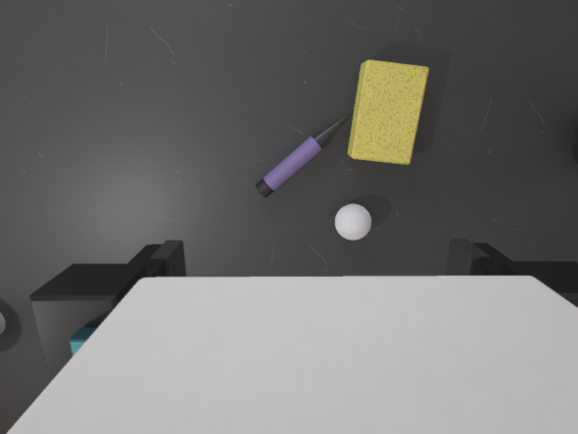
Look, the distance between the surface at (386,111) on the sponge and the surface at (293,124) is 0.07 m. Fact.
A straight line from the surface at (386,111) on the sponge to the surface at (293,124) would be 0.07 m long.
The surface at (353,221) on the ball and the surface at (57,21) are 0.257 m apart.
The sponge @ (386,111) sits 0.262 m from the camera.
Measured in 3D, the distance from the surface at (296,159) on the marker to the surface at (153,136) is 0.113 m.
